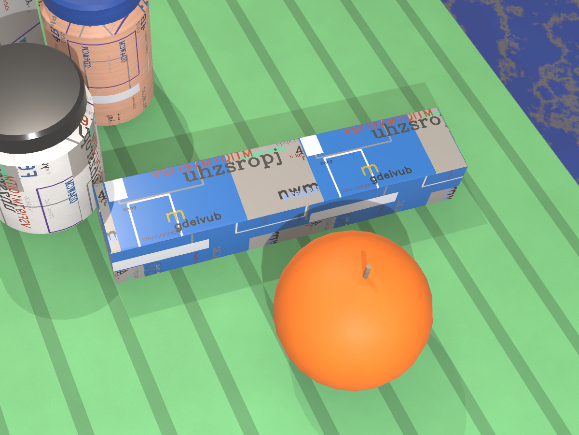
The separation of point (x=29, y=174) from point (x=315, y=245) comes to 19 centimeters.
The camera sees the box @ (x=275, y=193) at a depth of 60 centimeters.
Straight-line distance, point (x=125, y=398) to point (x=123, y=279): 8.6 centimeters.
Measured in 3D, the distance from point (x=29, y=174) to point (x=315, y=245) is 19 centimeters.
